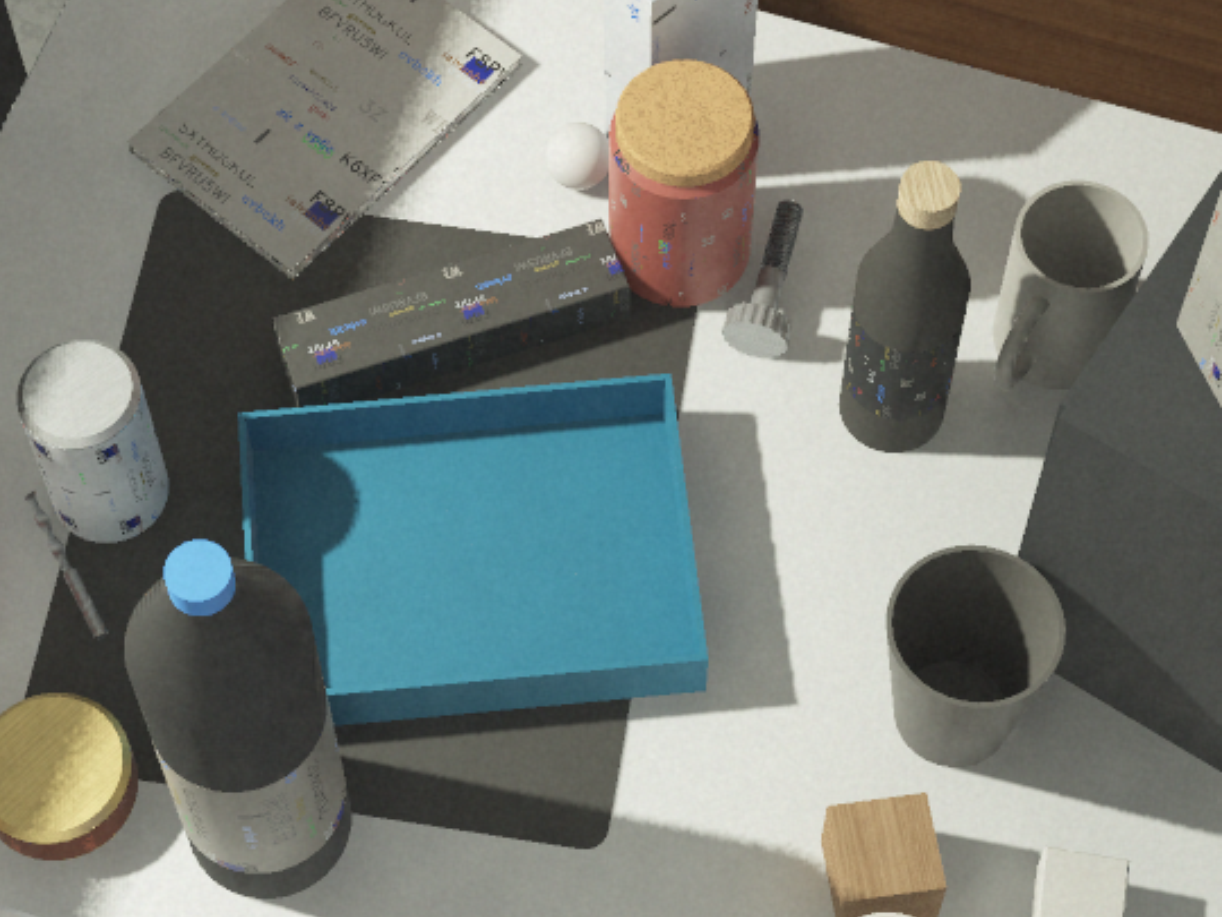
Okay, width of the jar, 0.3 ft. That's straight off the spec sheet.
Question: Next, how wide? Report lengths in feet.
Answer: 0.3 ft.

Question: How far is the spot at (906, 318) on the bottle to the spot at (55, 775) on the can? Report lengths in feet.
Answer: Approx. 1.9 ft.

